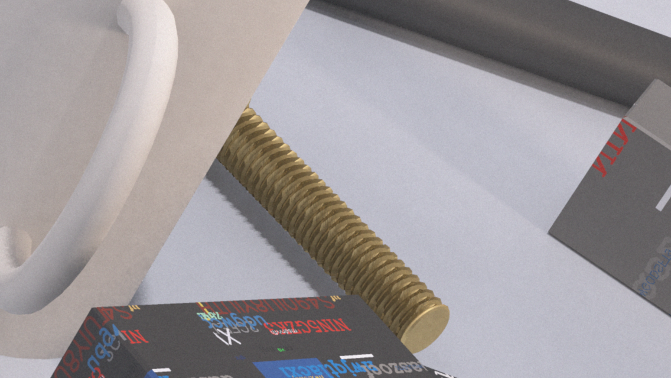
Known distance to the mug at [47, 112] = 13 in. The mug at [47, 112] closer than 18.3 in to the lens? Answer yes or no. Yes
